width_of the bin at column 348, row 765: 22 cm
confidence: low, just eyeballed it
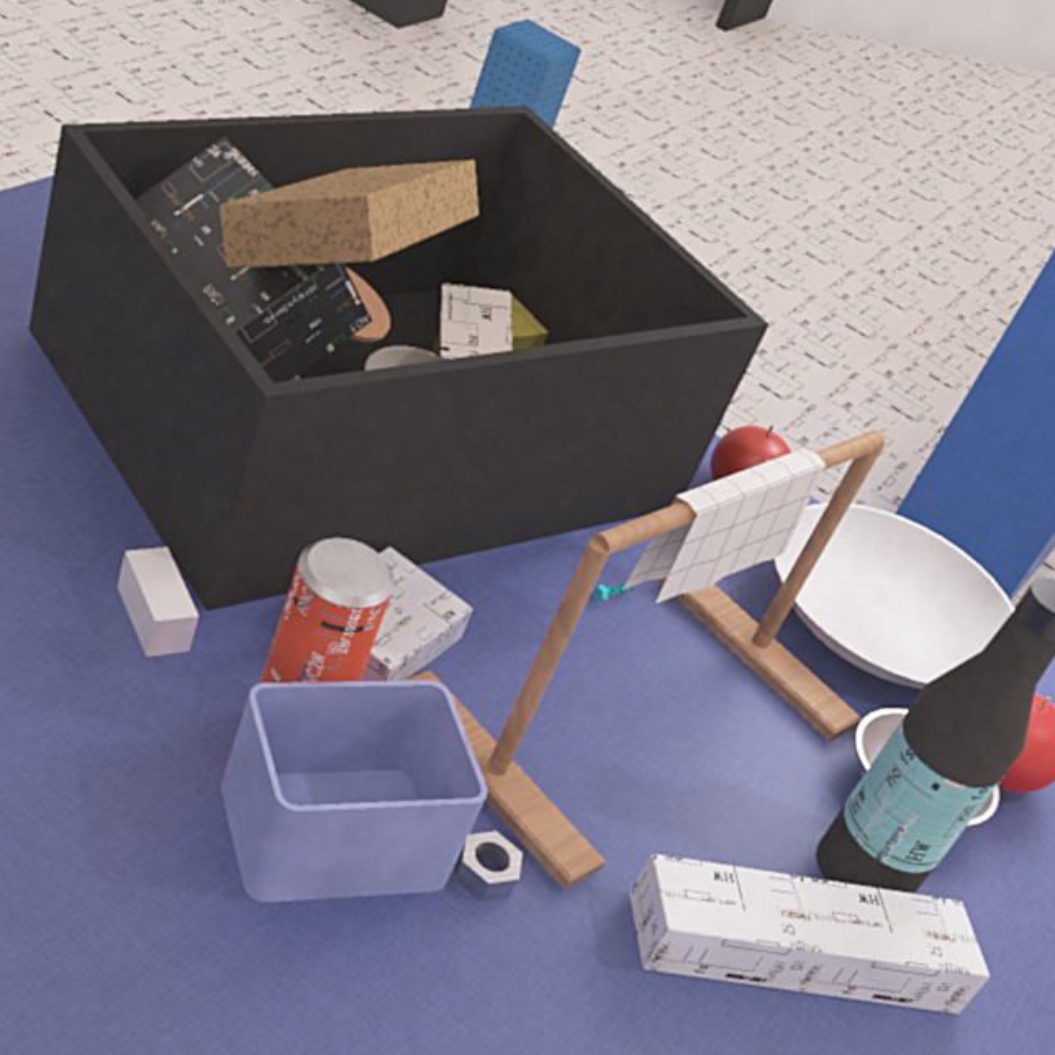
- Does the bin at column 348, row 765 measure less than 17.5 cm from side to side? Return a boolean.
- True
